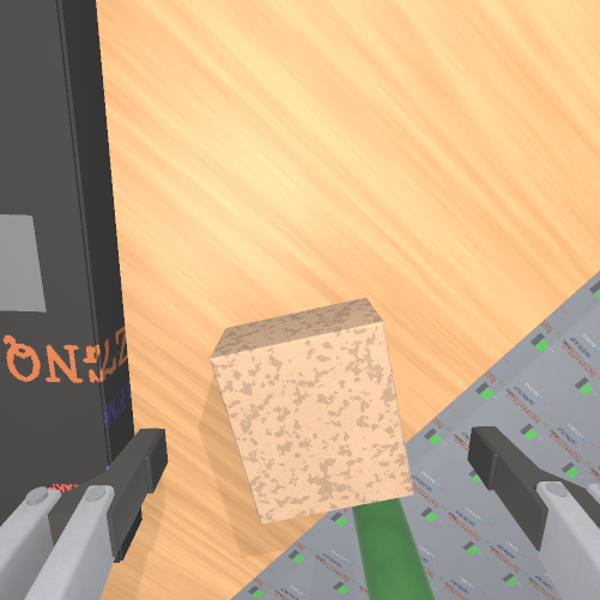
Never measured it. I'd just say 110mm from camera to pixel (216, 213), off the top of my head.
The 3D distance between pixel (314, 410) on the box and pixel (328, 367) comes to 16mm.
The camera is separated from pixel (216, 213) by 129mm.
